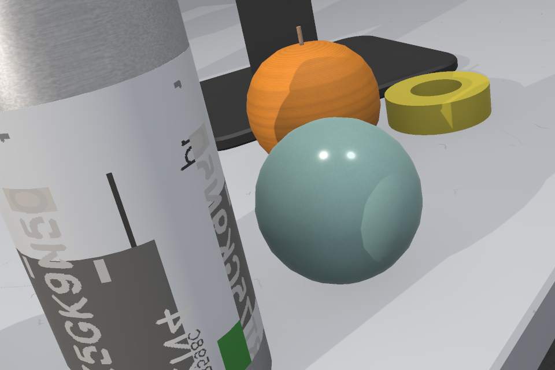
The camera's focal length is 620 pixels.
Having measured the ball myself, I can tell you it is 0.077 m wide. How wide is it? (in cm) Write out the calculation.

Physical span = 7.7 cm (given)
There's nothing to calculate: the width is 7.7 cm.
